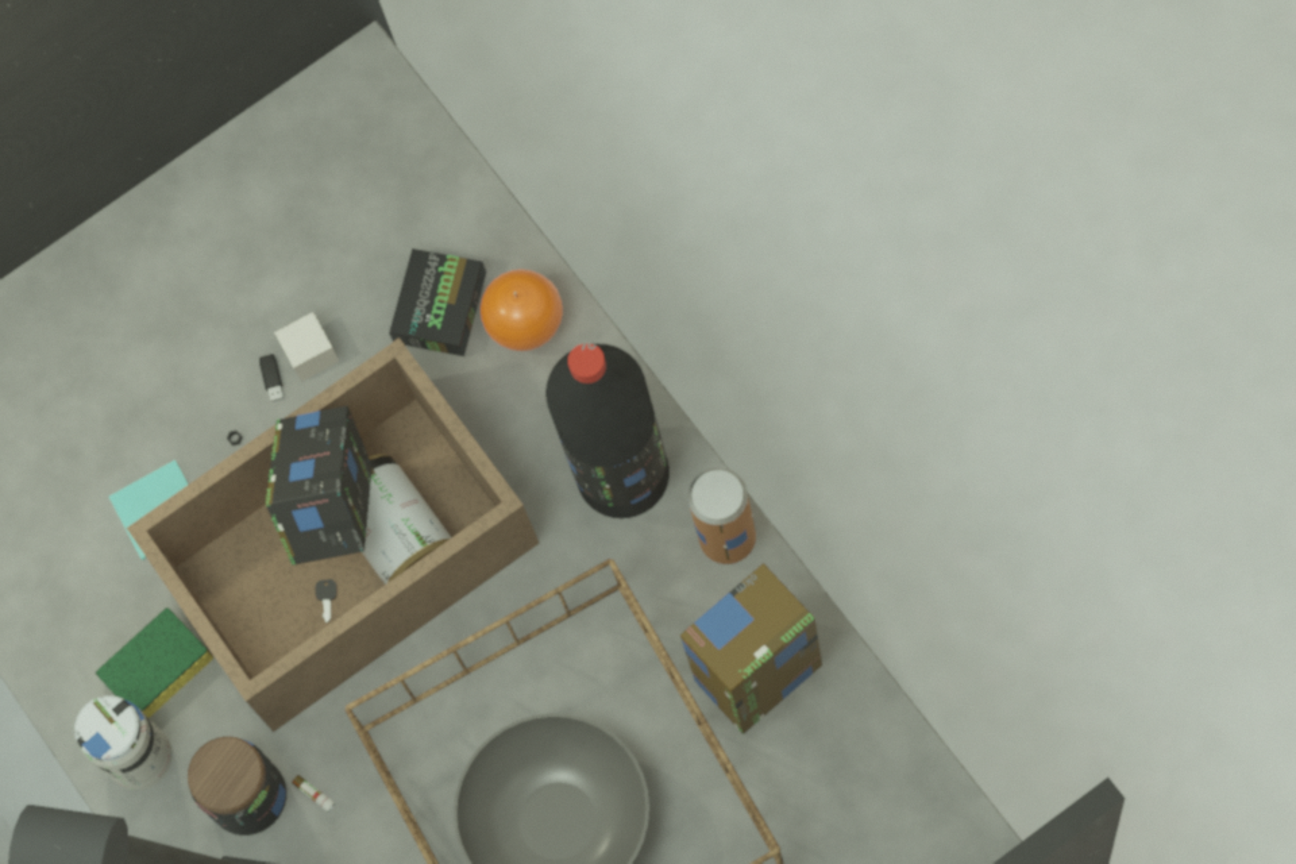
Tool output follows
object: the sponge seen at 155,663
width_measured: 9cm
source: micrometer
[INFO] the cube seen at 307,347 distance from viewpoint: 303cm
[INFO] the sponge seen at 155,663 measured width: 9cm
